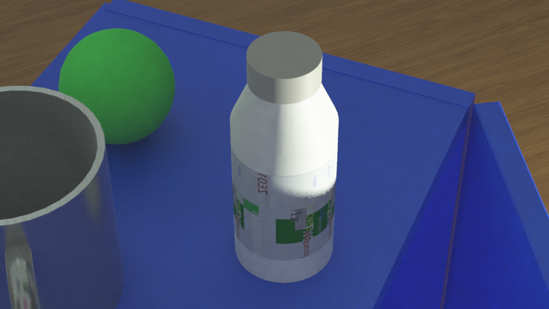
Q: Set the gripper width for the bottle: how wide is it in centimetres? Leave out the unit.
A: 4.4
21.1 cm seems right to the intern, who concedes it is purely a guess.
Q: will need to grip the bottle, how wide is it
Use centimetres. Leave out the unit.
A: 4.4
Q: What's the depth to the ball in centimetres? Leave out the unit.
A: 55.7
